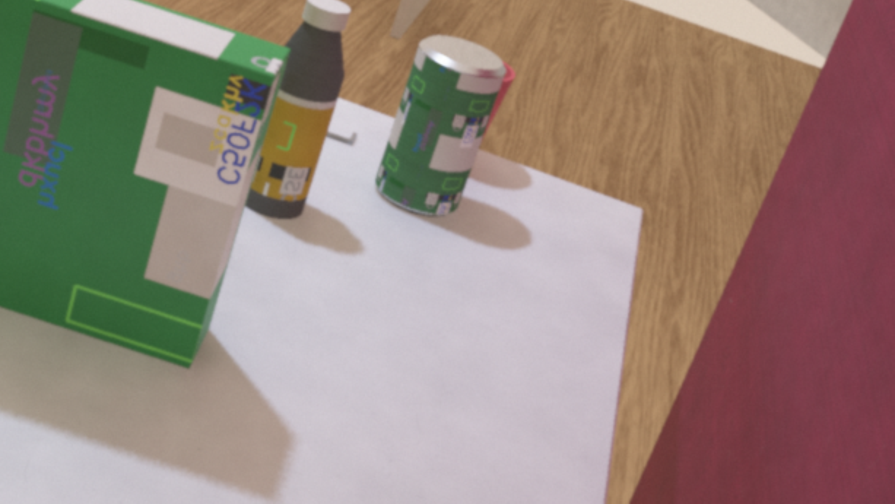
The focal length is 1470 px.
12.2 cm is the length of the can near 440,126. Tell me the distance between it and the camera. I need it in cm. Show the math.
True size ≈ 12.2 cm, as given
Opposite edges: (411, 212), (468, 42)
Size in the image = sqrt((468 - 411)^2 + (212 - 42)^2) = 179 px
Distance = focal length * true size / size in the image = 1470 * 12.2 / 179 = 100.2 cm
